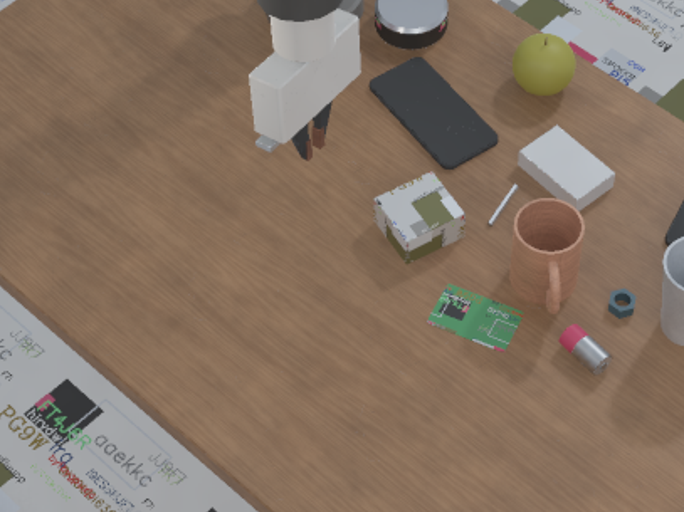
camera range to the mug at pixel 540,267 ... 1.63 meters
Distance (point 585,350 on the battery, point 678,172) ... 0.27 meters
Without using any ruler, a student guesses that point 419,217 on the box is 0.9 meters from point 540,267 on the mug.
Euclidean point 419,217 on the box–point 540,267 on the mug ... 0.15 meters
